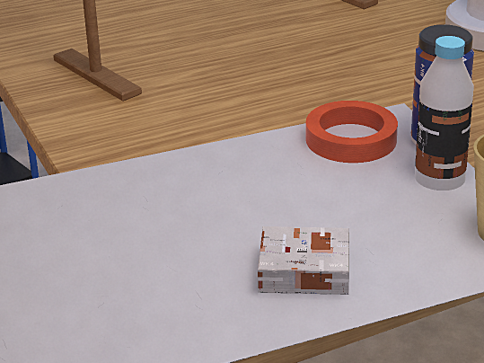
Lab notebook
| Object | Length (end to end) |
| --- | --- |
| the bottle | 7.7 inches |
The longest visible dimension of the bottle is 7.7 inches.
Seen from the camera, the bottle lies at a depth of 51.1 inches.
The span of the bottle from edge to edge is 2.5 inches.
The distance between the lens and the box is 45.8 inches.
